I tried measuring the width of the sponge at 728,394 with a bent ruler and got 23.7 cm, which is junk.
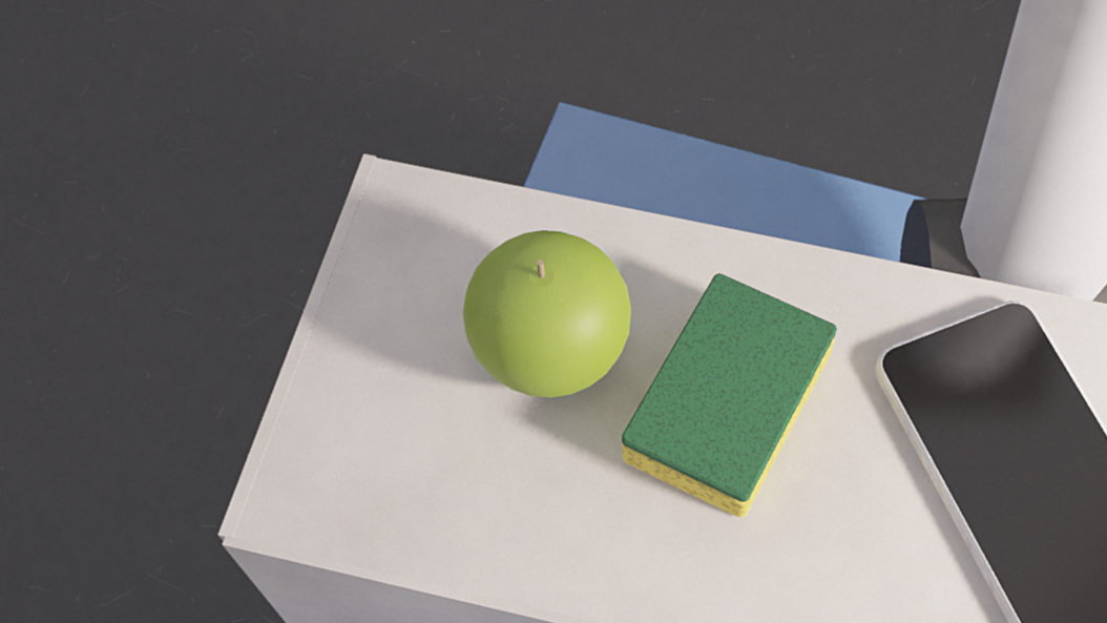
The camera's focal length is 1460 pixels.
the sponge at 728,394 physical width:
5.9 cm
